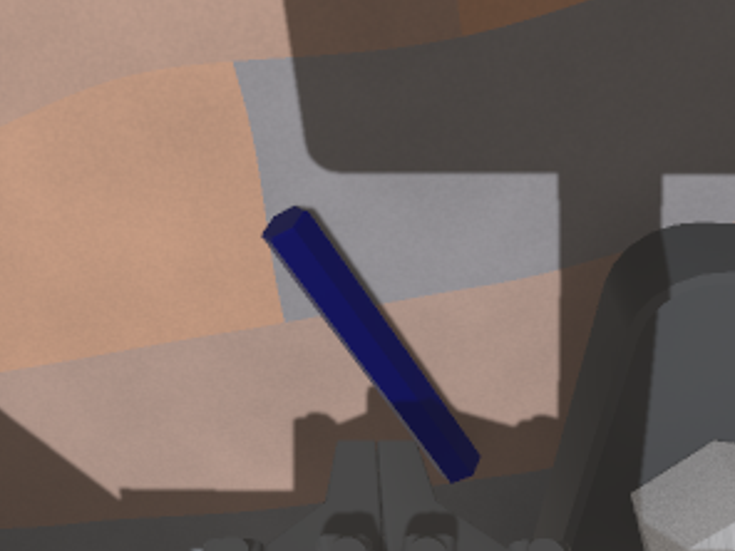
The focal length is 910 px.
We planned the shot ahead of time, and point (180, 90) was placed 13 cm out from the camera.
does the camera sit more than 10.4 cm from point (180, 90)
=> yes
